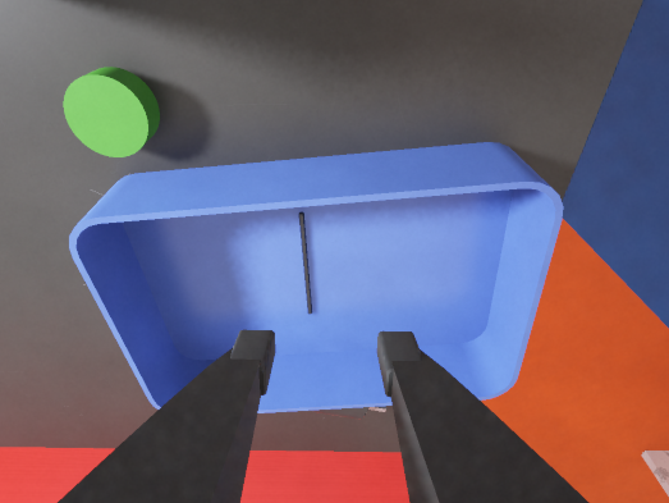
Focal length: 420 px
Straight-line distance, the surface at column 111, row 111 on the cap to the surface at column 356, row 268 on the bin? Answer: approx. 169mm
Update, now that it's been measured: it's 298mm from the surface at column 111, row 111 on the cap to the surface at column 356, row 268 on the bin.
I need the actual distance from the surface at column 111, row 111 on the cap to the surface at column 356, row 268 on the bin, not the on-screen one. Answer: 298mm
